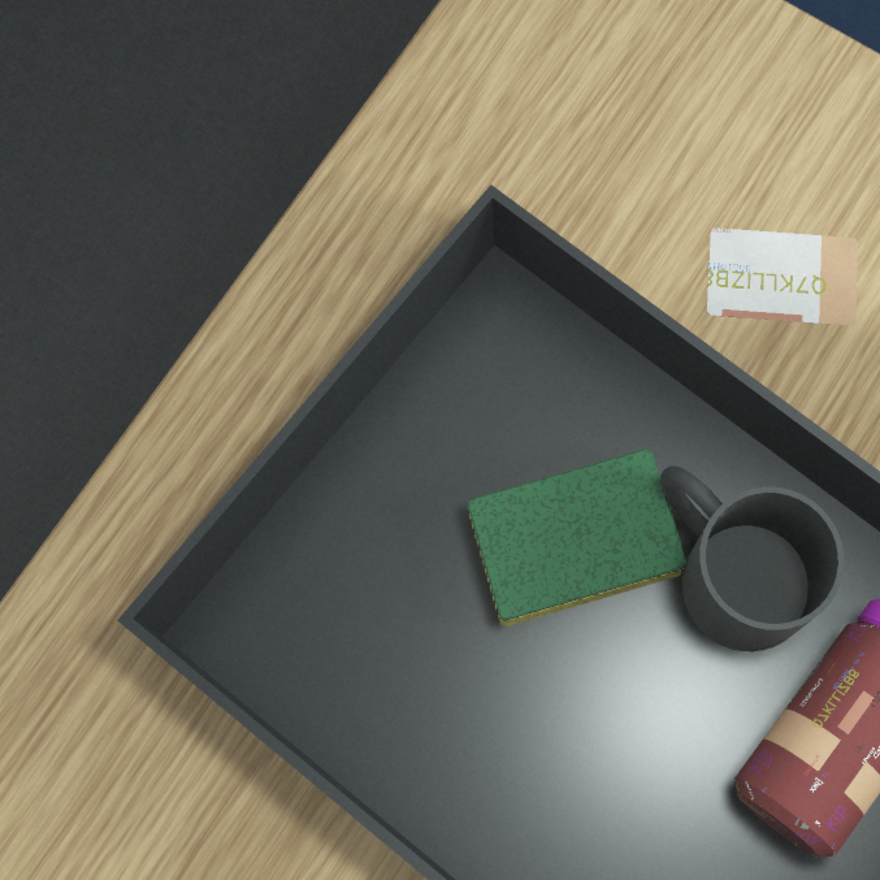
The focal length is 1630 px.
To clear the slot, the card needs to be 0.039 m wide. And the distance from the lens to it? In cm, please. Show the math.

Real span ~ 5.3 cm
Edge pixels: (780, 320), (786, 233)
Apparent span = sqrt((786 - 780)**2 + (320 - 233)**2) = 87 px
Depth = focal length * real span / apparent span = 1630 * 5.3 / 87 = 99.3 cm
